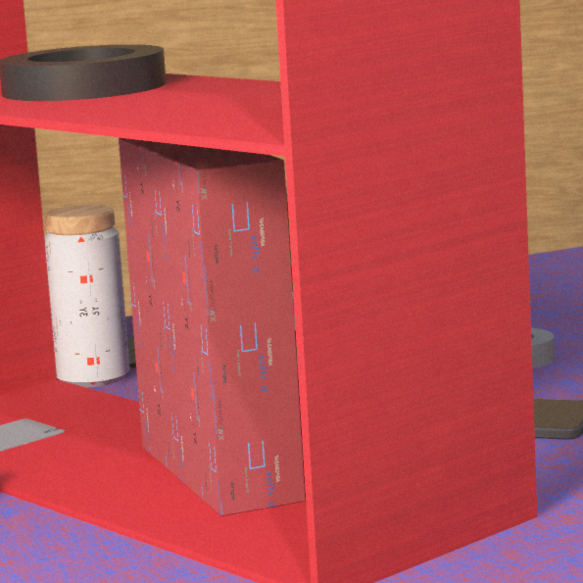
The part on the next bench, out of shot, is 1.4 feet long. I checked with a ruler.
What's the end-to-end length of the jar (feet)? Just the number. 0.5
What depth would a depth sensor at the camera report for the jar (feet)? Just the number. 5.4
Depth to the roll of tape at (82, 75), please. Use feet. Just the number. 4.5
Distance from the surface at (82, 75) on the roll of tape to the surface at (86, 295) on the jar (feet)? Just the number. 1
